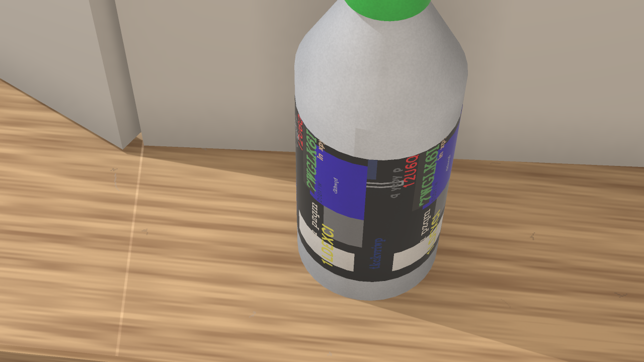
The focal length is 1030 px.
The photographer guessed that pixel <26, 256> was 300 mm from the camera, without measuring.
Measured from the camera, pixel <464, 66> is 362 mm away.
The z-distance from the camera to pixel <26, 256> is 447 mm.
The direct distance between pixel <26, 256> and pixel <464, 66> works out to 210 mm.
